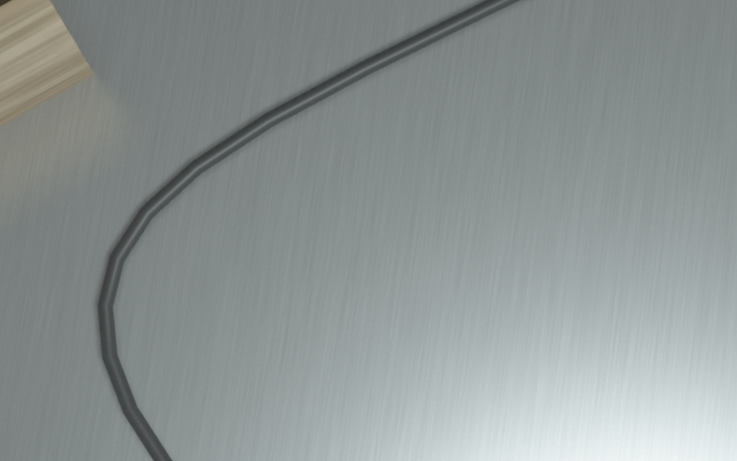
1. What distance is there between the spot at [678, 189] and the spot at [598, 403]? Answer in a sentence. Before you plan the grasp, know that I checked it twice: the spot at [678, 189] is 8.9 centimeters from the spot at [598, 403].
It comes to 8.9 centimeters.
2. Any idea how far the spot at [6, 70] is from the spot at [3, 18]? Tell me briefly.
4.5 centimeters
